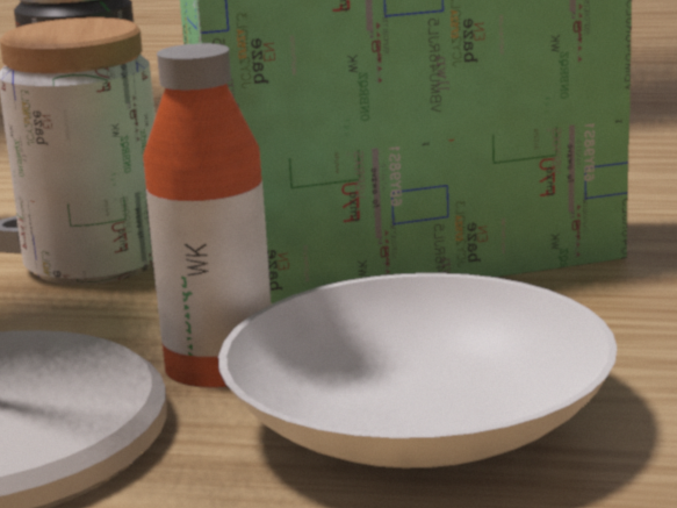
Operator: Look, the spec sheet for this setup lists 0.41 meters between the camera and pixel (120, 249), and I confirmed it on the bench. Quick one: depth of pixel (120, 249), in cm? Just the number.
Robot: 41
